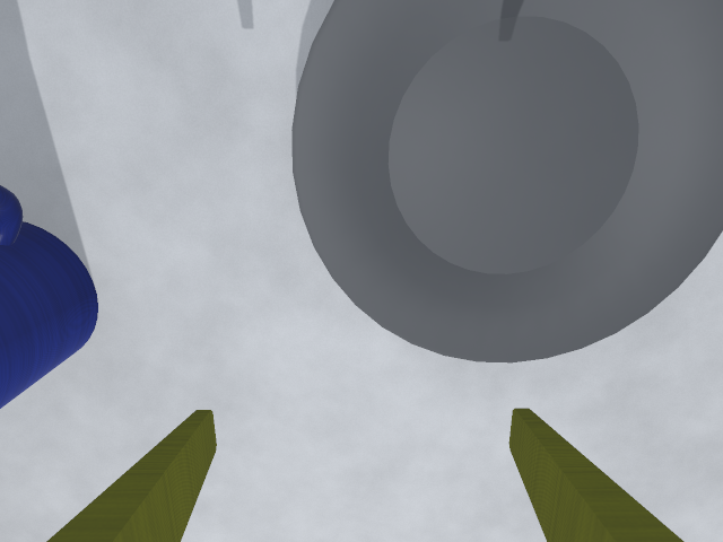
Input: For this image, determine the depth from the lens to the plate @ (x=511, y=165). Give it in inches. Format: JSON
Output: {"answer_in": 8.9}
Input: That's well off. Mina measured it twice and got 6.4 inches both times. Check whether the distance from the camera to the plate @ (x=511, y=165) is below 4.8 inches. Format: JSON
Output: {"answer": false}
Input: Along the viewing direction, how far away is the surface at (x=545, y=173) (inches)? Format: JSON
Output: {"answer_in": 6.4}
